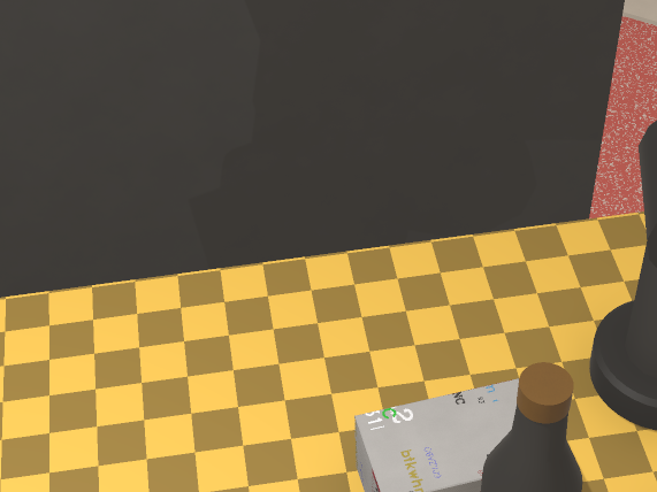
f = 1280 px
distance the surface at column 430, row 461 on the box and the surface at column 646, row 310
19.2cm.
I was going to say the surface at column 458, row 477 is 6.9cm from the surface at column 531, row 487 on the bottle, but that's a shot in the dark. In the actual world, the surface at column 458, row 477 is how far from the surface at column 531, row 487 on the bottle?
12.3cm.
